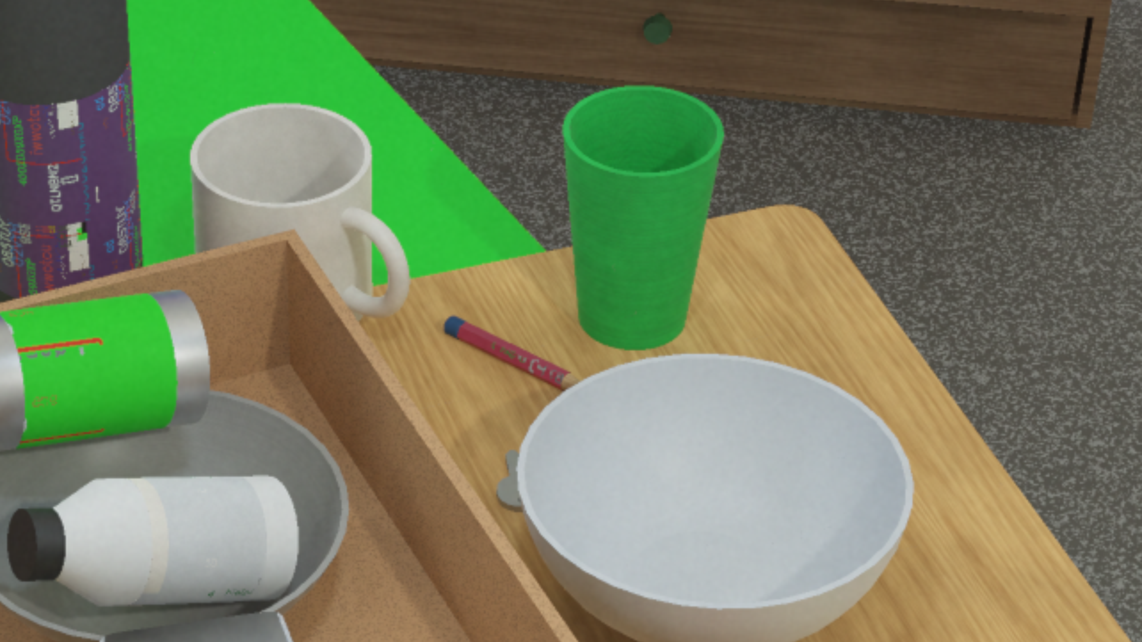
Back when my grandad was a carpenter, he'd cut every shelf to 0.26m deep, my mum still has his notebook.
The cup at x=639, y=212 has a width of 0.06m.
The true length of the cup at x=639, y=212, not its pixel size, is 0.12m.
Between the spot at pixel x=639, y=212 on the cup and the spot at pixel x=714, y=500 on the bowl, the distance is 0.14m.
